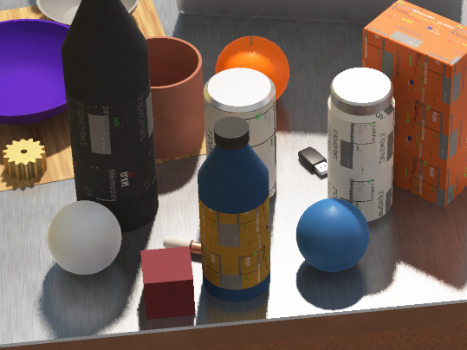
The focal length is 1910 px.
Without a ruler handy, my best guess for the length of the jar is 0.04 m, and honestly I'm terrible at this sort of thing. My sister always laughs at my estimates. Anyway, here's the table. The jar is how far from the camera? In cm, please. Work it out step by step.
True span ≈ 13.6 cm
Edge pixels: (361, 68), (361, 210)
Span in pixels = 210 - 68 = 142 px
Depth = focal length * true span / span in pixels = 1910 * 13.6 / 142 = 182.9 cm
